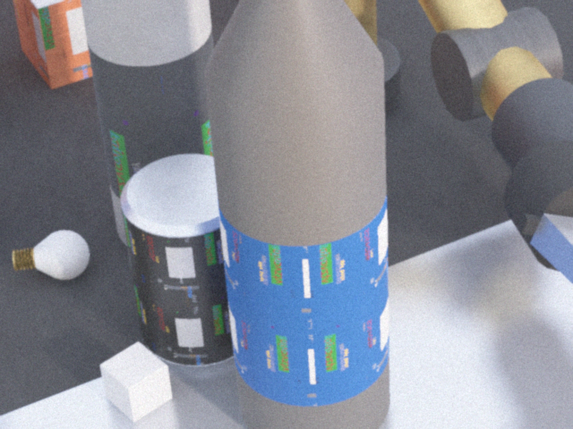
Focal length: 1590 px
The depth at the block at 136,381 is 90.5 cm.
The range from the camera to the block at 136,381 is 90.5 cm.
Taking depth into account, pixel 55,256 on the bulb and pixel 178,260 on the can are 13.6 cm apart.
